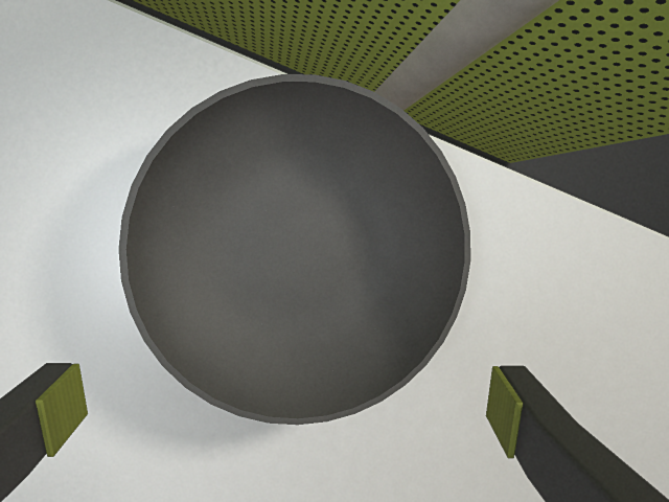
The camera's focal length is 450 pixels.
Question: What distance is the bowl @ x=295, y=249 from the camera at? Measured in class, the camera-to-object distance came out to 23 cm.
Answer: 23 cm from the camera.

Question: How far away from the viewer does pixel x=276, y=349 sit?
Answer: It's 22.8 cm away.

